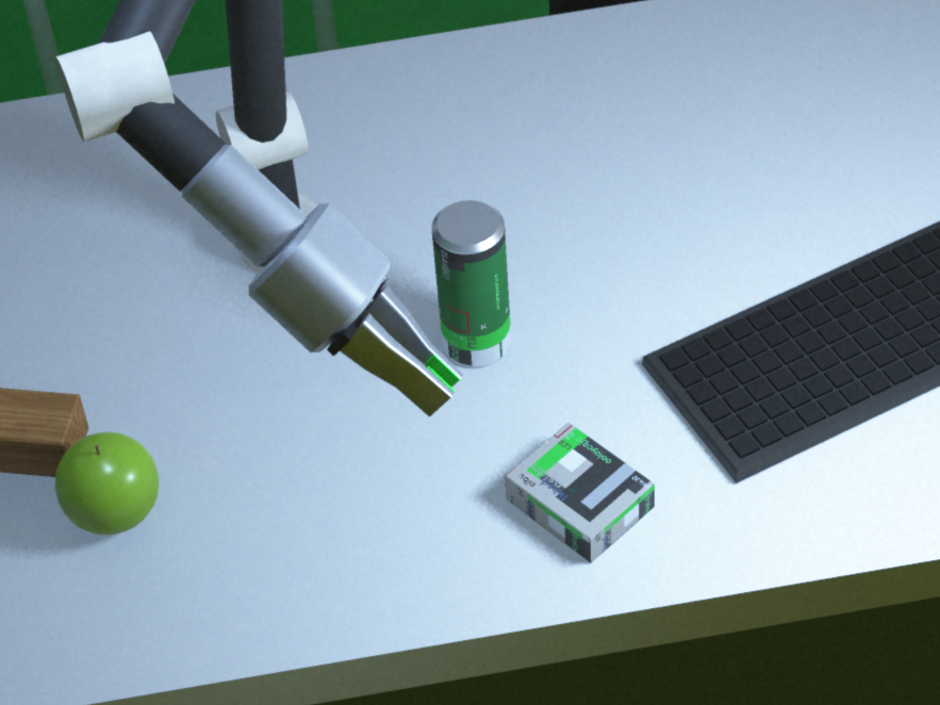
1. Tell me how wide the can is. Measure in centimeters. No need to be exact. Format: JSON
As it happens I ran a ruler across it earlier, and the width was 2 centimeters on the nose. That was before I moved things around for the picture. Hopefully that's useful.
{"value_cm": 2}
